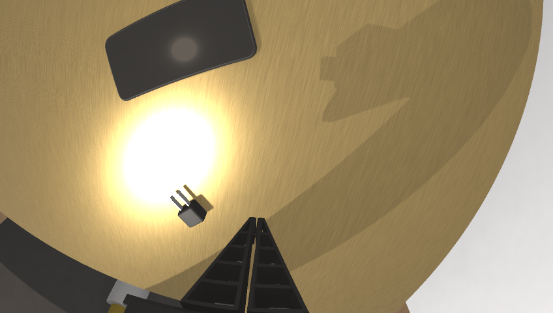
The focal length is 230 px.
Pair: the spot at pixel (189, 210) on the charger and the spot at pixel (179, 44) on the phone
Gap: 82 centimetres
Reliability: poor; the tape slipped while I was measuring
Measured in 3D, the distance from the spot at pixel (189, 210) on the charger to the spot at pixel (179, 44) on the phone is 16.4 centimetres.
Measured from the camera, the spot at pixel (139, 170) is 23.1 centimetres away.
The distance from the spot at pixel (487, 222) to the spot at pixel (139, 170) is 54.2 centimetres.
